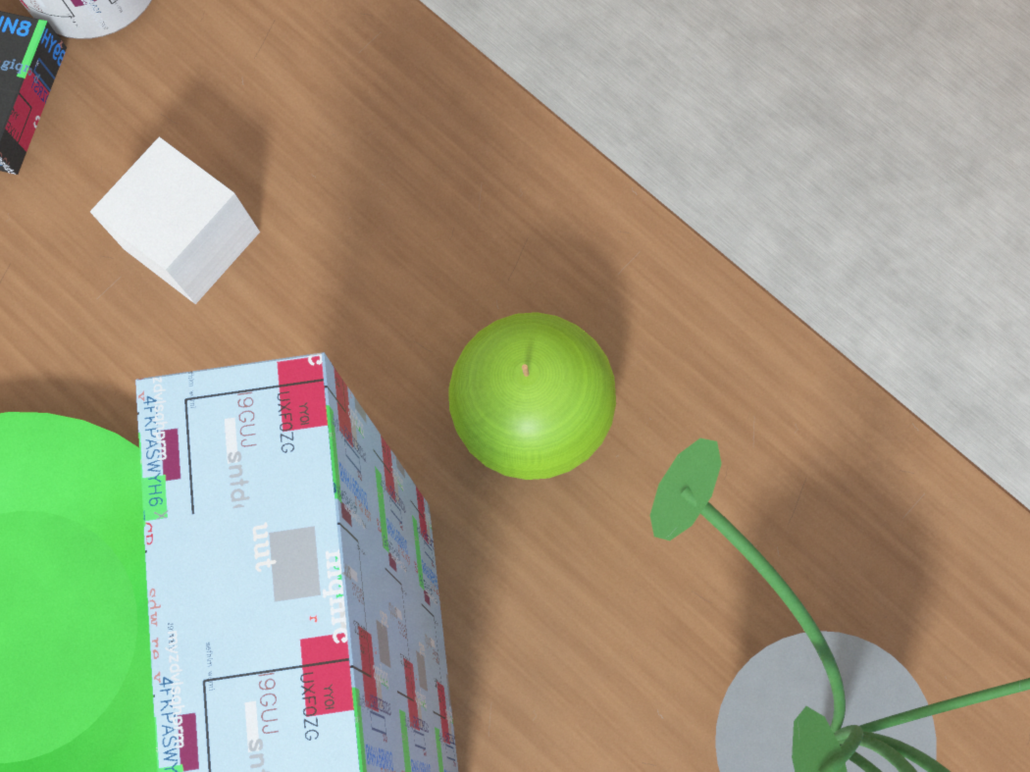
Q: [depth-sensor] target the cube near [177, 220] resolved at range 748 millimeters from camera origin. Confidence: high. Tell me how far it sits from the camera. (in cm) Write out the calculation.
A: Depth ≈ 74.8 cm (as stated)
No estimate is needed, so the answer is 74.8 cm.
